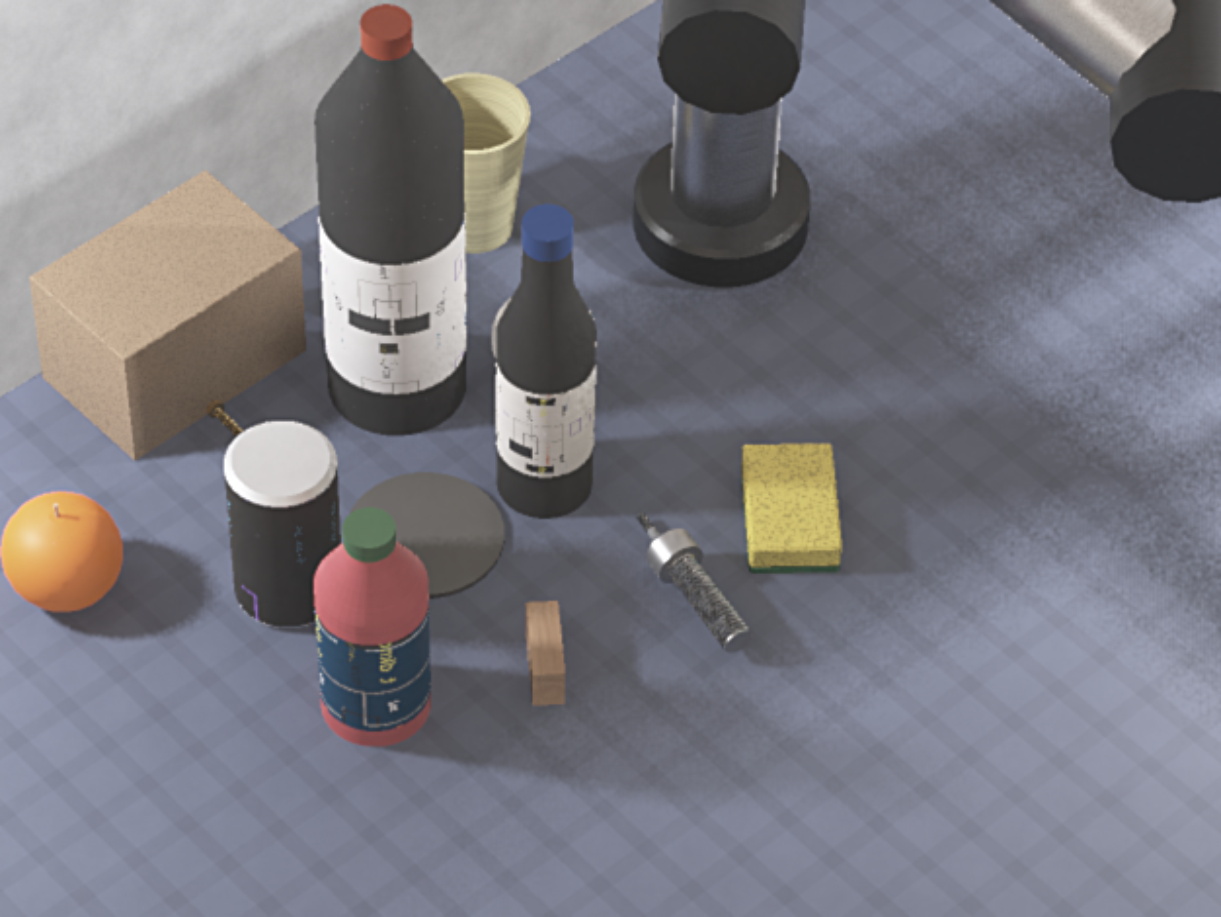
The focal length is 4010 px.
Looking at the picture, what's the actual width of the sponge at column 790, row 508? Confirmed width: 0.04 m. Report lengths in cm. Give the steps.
Real span ≈ 4.0 cm (as stated)
Answer: 4.0 cm
